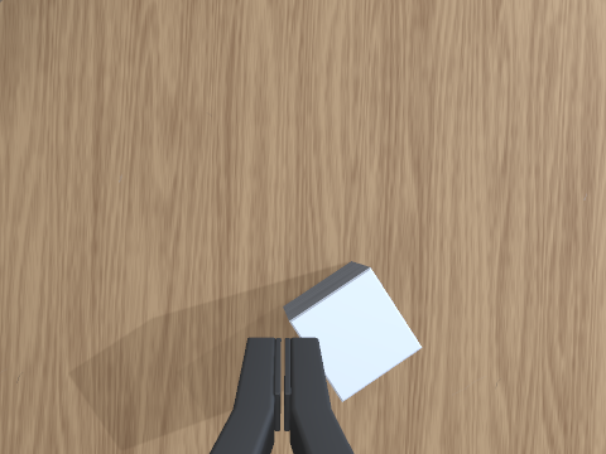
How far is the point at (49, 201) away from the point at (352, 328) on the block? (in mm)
138 millimeters.
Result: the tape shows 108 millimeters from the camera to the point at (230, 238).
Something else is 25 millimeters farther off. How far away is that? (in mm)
133 millimeters.
